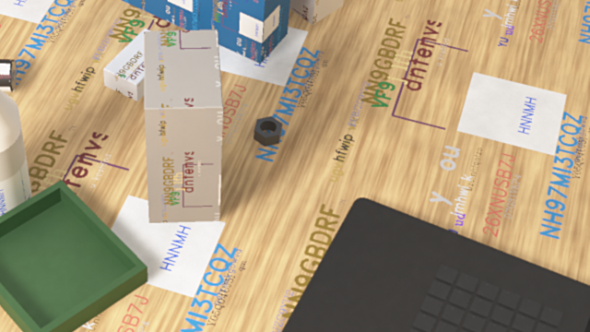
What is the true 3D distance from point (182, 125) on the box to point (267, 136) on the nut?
~173 millimetres
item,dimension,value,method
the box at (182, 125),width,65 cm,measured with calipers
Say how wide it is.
Roughly 65 millimetres. The 65 cm figure must have the wrong number or unit.
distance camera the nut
1158 millimetres from the camera.
